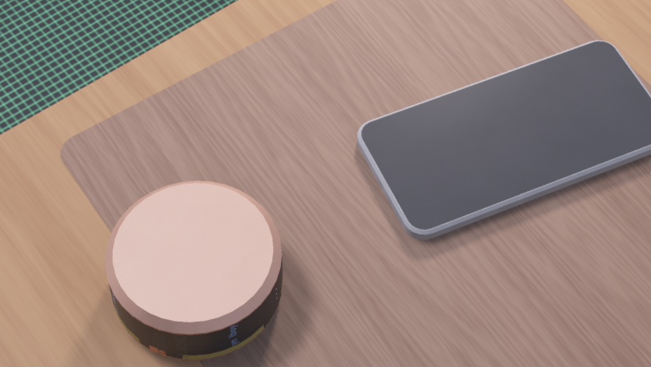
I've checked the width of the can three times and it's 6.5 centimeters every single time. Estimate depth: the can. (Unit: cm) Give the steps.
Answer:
Real span ≈ 6.5 cm (given)
Opposite edges: (108, 279), (281, 261)
Span in pixels = sqrt((281 - 108)^2 + (279 - 261)^2) = 174 px
Focal length ≈ 1410 px
Depth = focal length * real span / span in pixels = 1410 * 6.5 / 174 = 52.7 cm
